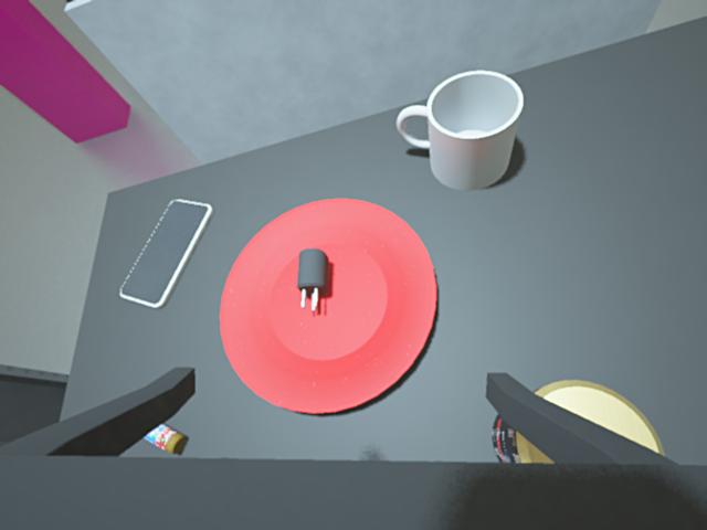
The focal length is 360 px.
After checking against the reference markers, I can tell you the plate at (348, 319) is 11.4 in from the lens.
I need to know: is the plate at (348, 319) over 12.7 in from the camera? Nope
